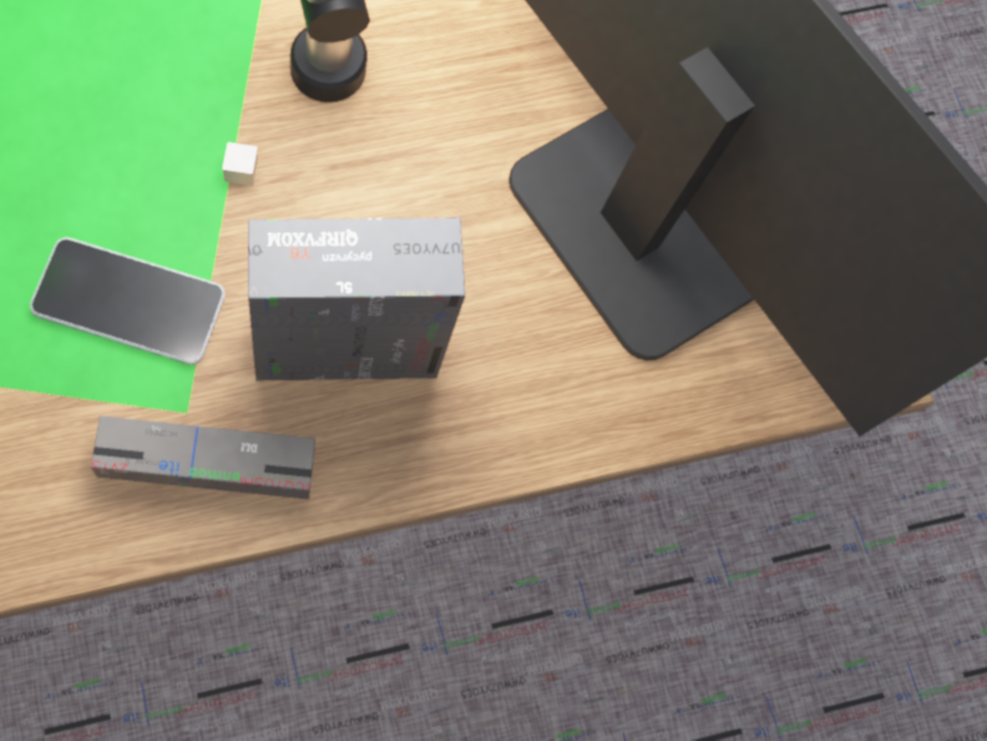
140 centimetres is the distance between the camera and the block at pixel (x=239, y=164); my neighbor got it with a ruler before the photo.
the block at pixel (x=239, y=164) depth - 140 centimetres
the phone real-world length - 18.3 centimetres
